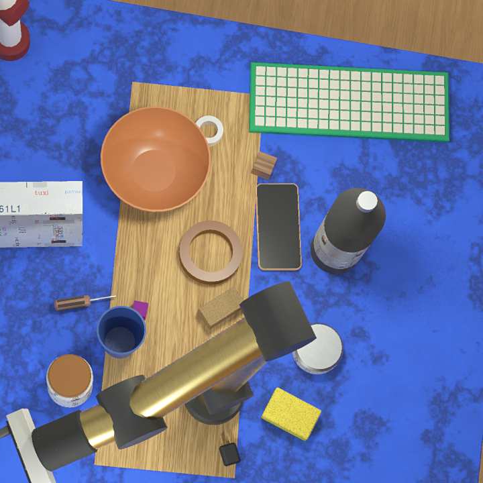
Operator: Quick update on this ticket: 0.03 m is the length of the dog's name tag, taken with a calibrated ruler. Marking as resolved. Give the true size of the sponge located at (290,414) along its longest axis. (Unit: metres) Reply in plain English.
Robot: The overall length of the sponge located at (290,414) works out to 0.09 m.
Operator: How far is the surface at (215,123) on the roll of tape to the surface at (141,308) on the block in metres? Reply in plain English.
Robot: The vector from the surface at (215,123) on the roll of tape to the surface at (141,308) on the block has a length of 0.36 m.
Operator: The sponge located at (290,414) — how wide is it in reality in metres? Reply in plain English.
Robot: Measured across, the sponge located at (290,414) comes to 0.06 m.
